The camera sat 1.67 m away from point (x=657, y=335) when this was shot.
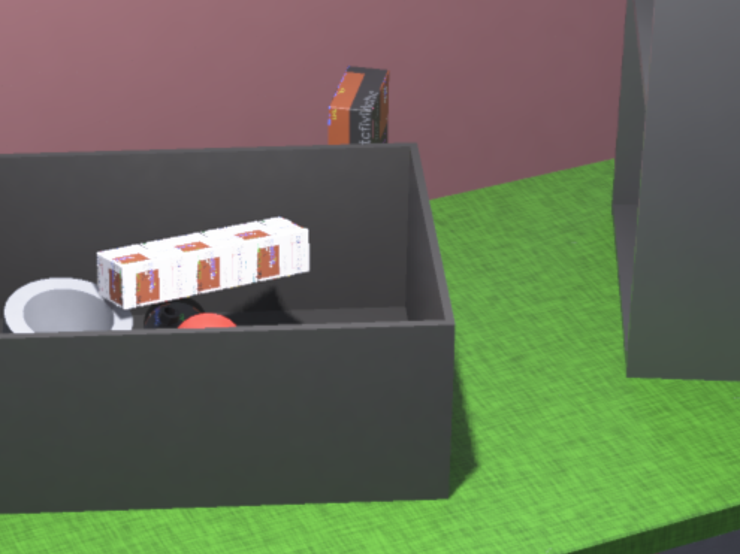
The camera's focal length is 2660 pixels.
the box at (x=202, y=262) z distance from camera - 1.59 m
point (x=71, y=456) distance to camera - 1.53 m
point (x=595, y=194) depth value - 1.89 m
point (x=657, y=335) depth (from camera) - 1.67 m
